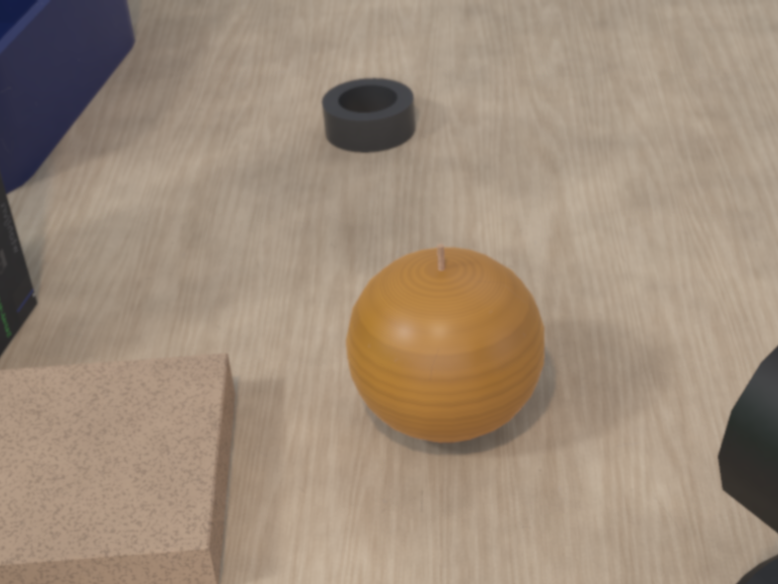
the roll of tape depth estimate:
696 millimeters
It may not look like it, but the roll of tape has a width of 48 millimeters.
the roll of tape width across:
48 millimeters
